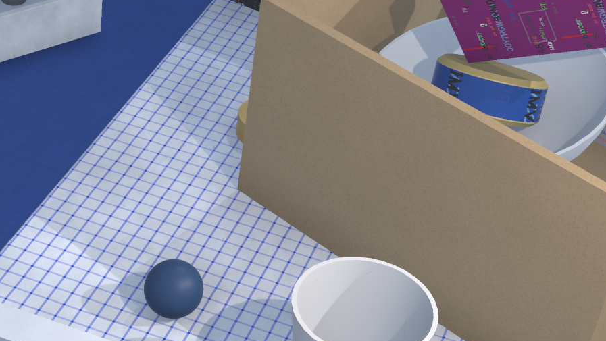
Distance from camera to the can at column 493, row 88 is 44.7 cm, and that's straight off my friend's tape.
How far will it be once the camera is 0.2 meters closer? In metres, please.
0.247 meters
